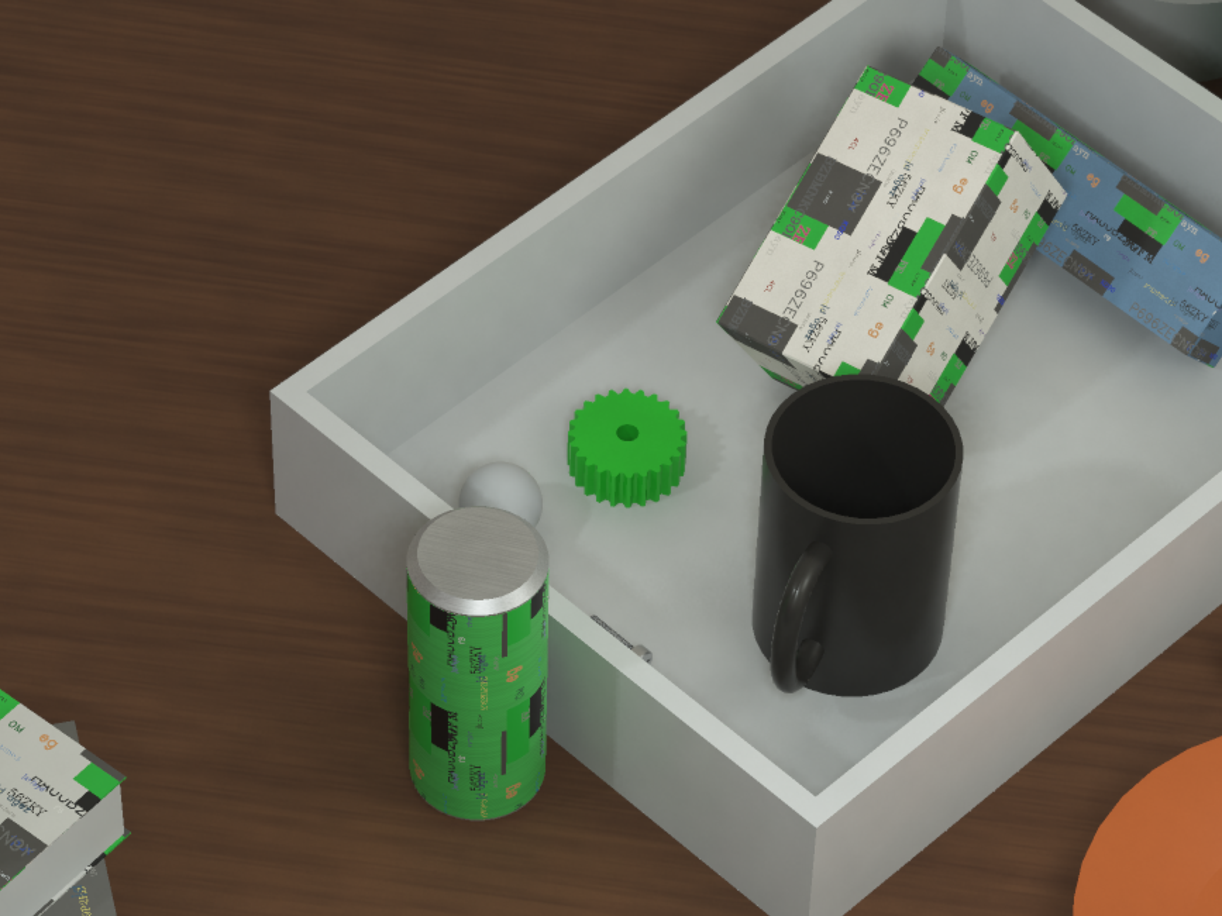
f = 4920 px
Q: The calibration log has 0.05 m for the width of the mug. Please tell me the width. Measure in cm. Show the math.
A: True size ~ 5.0 cm (as stated)
No estimate is needed, so the answer is 5.0 cm.
